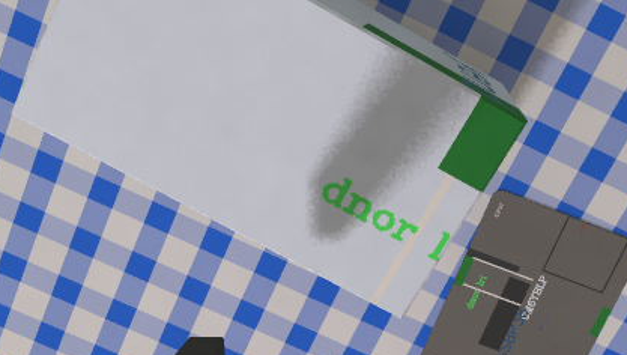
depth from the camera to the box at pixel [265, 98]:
13.7 centimetres
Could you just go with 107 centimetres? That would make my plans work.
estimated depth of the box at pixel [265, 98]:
13.7 centimetres
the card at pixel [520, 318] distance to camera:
20 centimetres
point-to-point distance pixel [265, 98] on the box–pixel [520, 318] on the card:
12.3 centimetres
